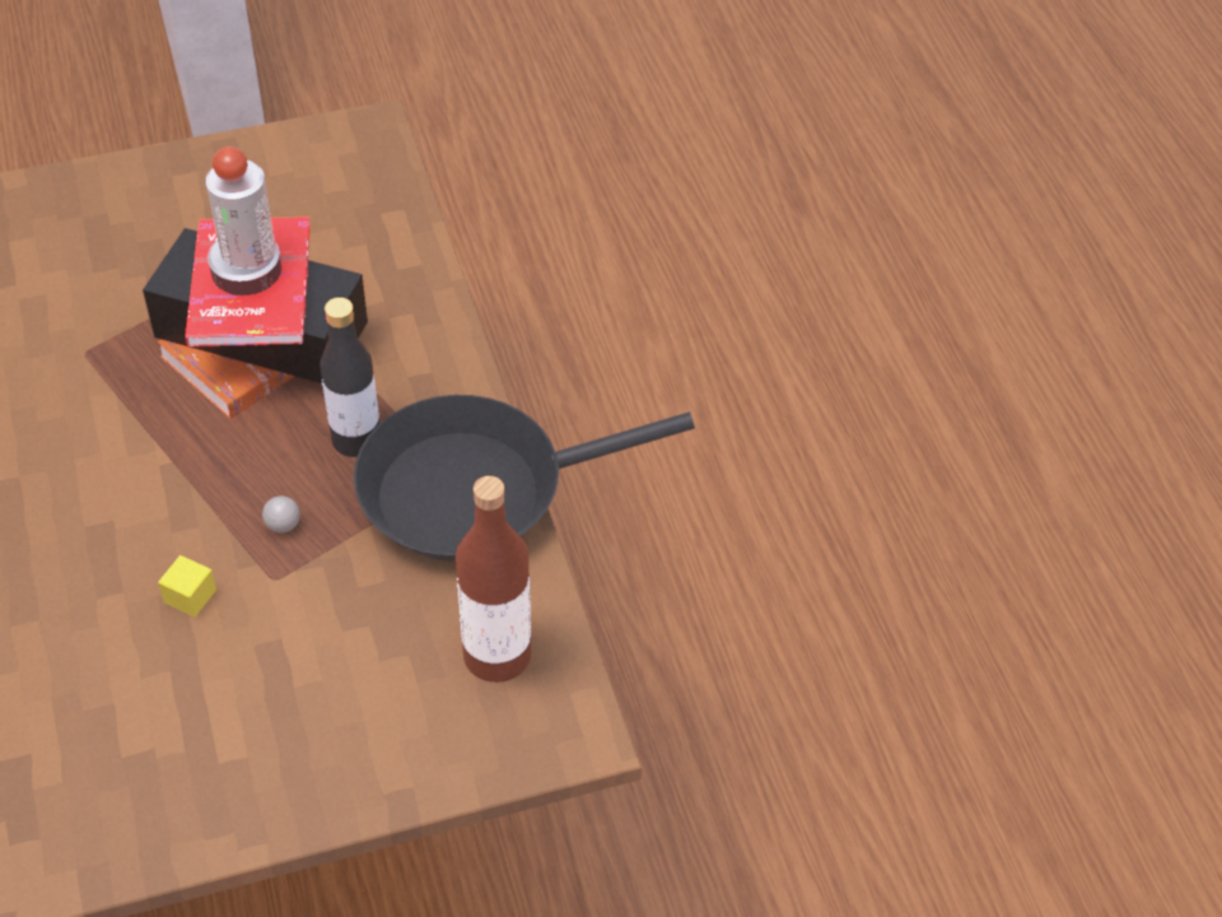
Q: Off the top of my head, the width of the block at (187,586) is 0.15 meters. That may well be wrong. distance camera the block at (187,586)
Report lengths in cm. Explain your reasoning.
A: Real size ≈ 5.5 cm
Opposite edges: (167, 570), (206, 601)
Size in pixels = √((206 - 167)² + (601 - 570)²) = 50 px
Focal length ≈ 1900 px
Distance from the camera = focal length · real size / size in pixels = 1900 · 5.5 / 50 = 209.0 cm
